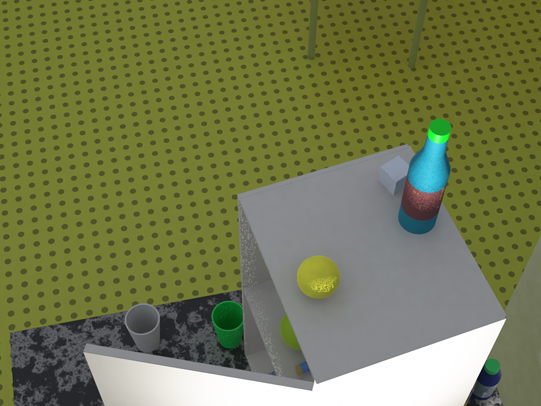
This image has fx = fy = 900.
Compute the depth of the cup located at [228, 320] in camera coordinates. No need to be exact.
6 ft from the camera.
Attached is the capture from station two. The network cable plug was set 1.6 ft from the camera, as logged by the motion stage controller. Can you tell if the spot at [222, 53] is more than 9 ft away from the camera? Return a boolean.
True
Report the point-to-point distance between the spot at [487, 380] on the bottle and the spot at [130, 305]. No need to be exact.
Looks like 4 ft.
